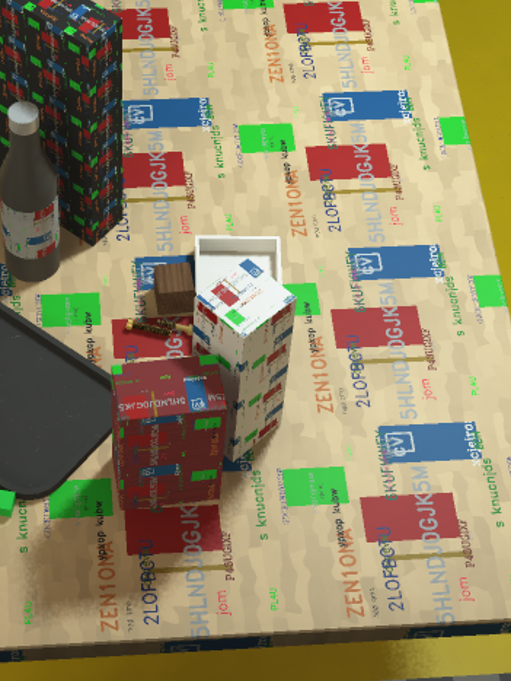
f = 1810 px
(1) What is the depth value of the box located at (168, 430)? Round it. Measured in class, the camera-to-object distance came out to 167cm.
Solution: 167cm
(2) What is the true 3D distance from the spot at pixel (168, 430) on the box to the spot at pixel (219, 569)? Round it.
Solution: 16cm
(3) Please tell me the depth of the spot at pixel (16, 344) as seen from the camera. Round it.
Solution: 188cm
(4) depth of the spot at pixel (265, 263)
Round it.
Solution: 196cm
